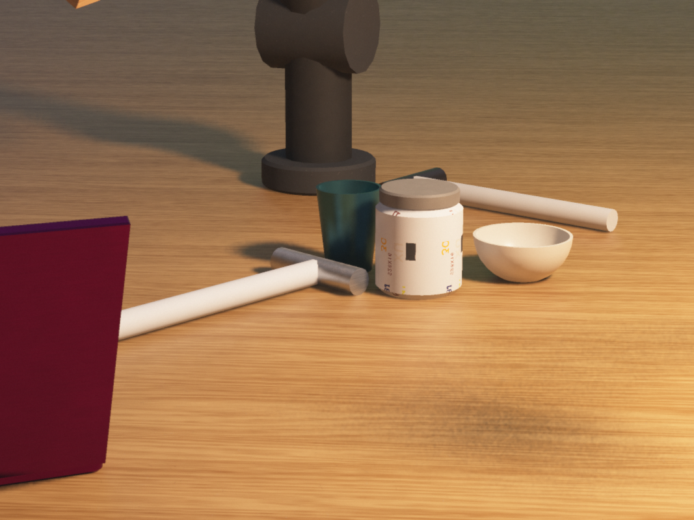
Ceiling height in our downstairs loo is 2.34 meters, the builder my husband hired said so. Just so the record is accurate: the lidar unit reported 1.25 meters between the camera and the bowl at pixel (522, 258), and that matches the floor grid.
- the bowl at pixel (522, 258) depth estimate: 1.25 meters
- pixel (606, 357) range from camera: 1.1 meters
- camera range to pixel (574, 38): 2.77 meters
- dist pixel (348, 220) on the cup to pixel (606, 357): 0.28 meters
